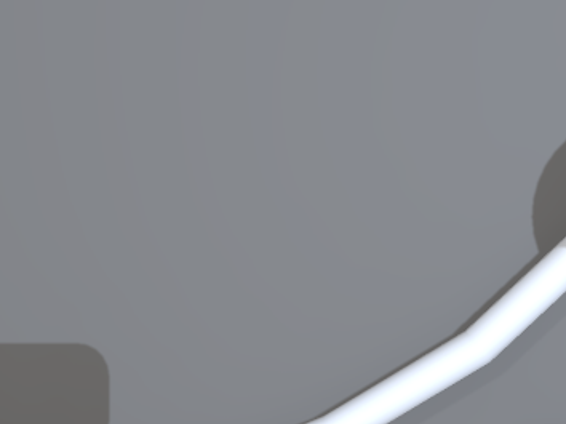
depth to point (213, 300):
0.128 m
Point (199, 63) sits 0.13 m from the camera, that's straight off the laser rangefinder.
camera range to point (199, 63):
0.13 m
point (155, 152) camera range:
0.13 m
